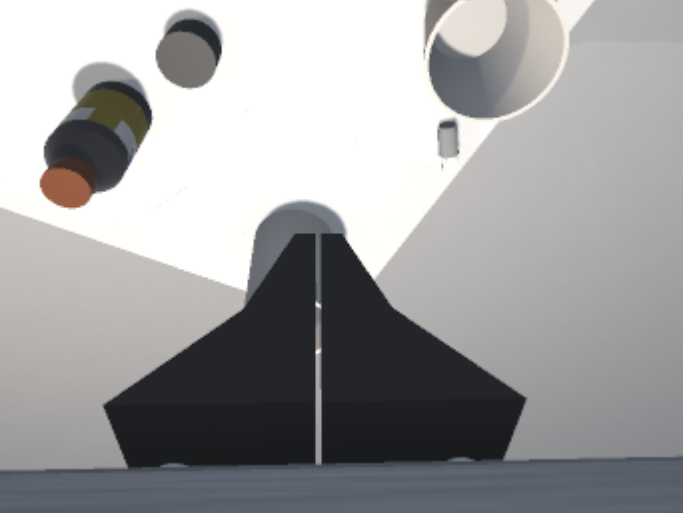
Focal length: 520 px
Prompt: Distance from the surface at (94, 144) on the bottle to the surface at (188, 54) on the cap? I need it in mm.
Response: Roughly 86 mm.

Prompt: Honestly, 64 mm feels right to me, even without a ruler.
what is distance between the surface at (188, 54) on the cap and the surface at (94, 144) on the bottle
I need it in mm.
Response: Roughly 86 mm.

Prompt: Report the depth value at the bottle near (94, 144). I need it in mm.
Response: Roughly 328 mm.

